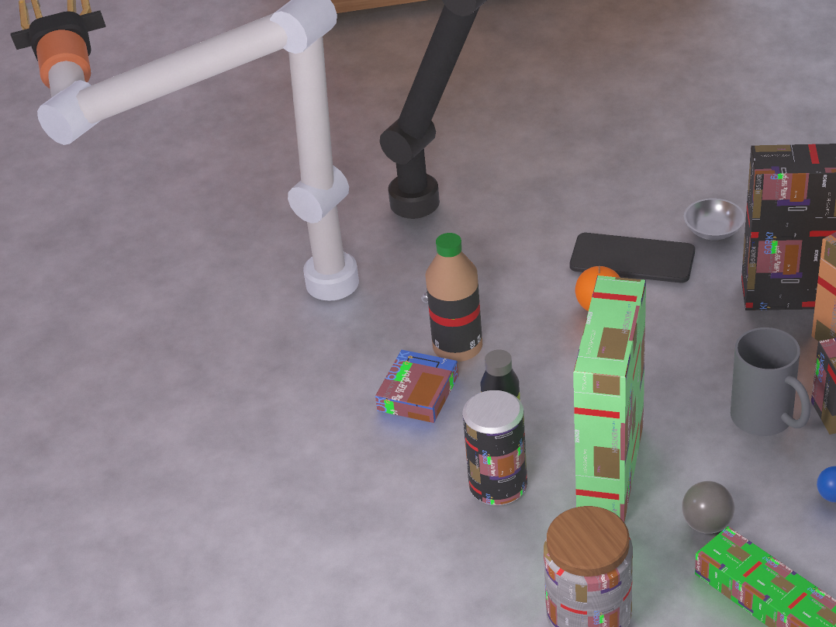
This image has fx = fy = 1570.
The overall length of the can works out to 0.13 m.
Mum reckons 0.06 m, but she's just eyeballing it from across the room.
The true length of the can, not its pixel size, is 0.13 m.
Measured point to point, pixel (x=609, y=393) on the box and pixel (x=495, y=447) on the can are 0.16 m apart.
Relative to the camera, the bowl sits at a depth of 2.11 m.
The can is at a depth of 1.68 m.
